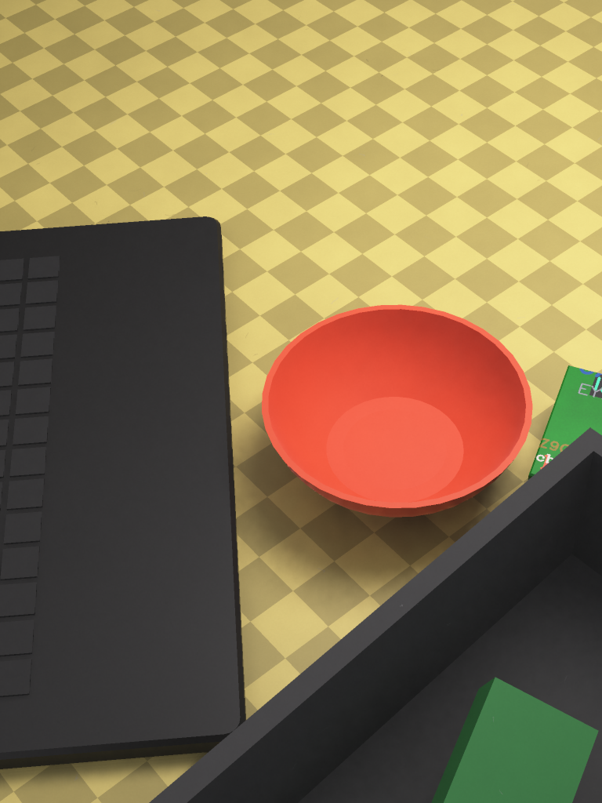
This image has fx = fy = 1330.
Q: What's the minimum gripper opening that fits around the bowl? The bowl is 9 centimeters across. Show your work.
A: Actual size: about 9.0 cm (given)
There's nothing to calculate: the width is 9.0 cm.
